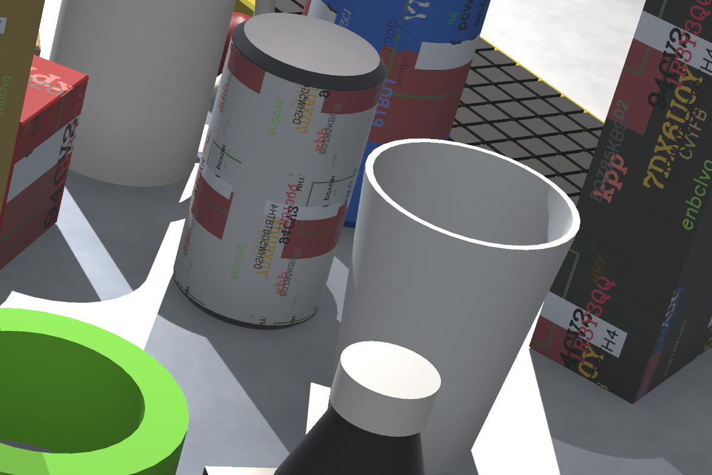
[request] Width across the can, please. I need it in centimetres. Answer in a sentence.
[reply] I'd estimate 6.5 cm.
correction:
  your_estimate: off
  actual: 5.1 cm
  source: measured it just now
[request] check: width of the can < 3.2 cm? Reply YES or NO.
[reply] NO
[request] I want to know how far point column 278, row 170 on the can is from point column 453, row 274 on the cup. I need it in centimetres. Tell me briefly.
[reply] Straight line: 9 cm.
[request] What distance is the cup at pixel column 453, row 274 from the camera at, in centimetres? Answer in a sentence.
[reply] The camera is 65.8 cm from the cup at pixel column 453, row 274.
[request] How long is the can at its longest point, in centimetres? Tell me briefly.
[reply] 10.5 cm.
